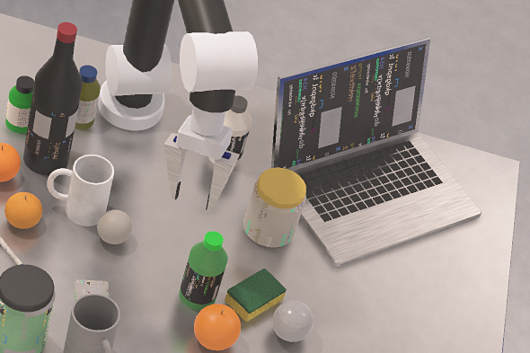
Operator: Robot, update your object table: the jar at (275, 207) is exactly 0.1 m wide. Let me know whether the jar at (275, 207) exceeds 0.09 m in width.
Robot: Yes.
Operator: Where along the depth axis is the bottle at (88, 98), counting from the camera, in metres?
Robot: 3.21 m.
